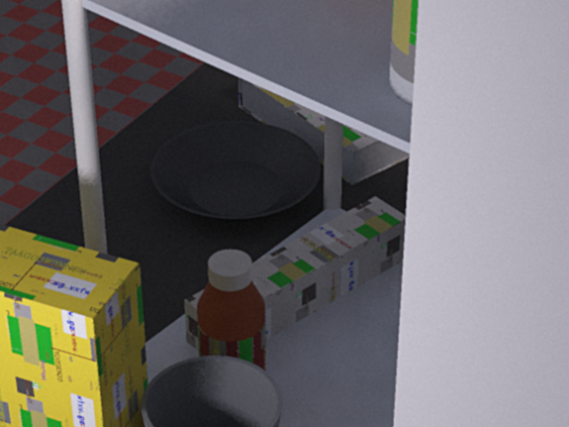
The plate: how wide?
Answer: Approximately 144 mm
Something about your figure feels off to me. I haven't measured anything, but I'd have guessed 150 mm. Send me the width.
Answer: Approximately 144 mm
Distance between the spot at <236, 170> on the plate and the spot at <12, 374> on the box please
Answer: Approximately 463 mm
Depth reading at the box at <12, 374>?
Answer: Approximately 1026 mm
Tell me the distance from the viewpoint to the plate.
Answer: Approximately 1446 mm
